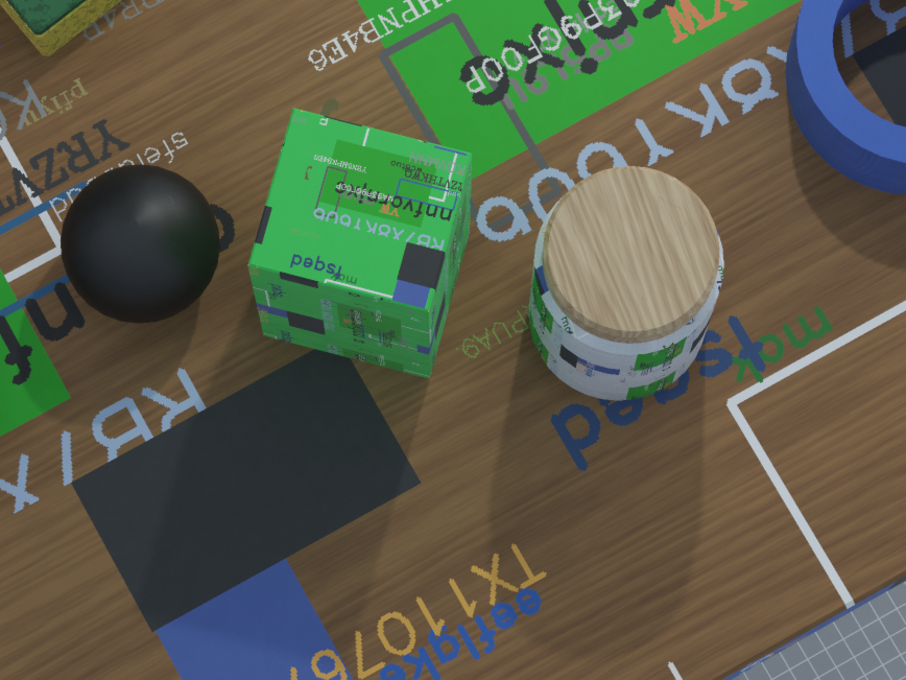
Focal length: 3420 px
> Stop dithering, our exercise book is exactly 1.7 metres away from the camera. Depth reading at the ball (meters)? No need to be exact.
1.4
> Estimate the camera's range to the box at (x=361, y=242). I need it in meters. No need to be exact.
1.3
